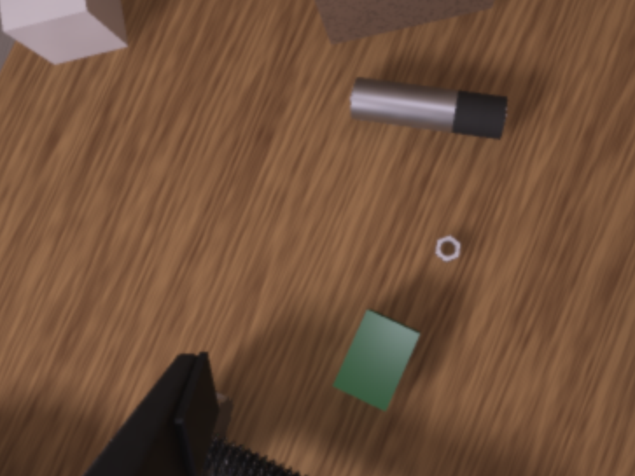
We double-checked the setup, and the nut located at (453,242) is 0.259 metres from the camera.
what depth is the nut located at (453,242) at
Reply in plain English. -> The camera sees the nut located at (453,242) at a depth of 0.259 metres.
